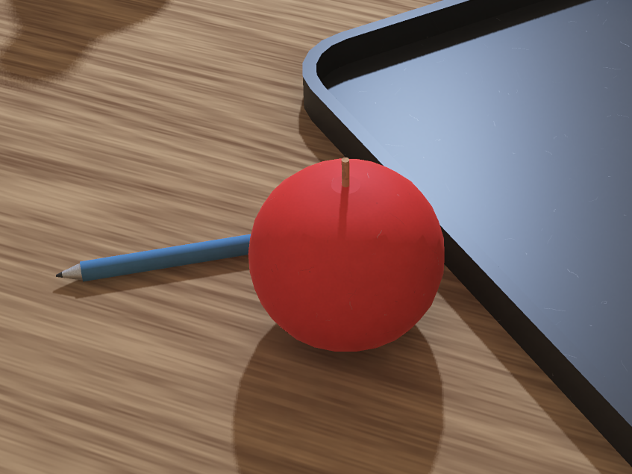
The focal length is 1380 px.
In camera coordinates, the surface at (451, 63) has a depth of 60 centimetres.
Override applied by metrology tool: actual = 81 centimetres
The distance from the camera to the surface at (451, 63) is 81 centimetres.
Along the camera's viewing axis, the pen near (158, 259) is 68 centimetres out.
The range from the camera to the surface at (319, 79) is 79 centimetres.
